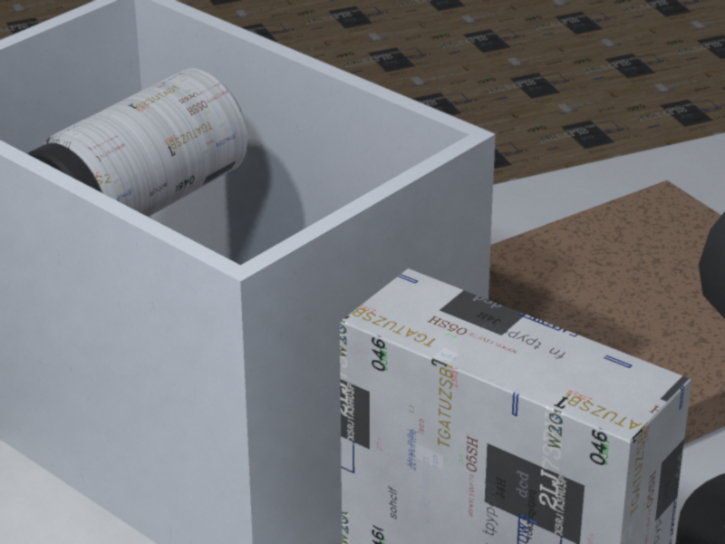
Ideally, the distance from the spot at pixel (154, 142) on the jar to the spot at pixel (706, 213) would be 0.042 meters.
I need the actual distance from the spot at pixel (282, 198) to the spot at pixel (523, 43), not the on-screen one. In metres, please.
About 2.566 meters.
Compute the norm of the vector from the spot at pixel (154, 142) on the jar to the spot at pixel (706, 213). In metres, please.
Estimated: 0.455 meters.
